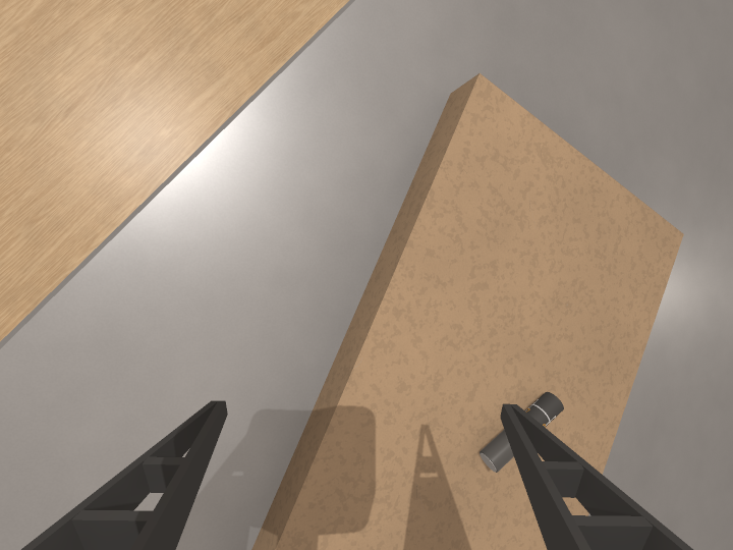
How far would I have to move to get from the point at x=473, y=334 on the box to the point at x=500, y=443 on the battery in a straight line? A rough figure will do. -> Roughly 5 cm in a straight line.
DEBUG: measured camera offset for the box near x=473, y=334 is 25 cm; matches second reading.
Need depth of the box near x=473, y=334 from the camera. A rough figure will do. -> 25 cm.
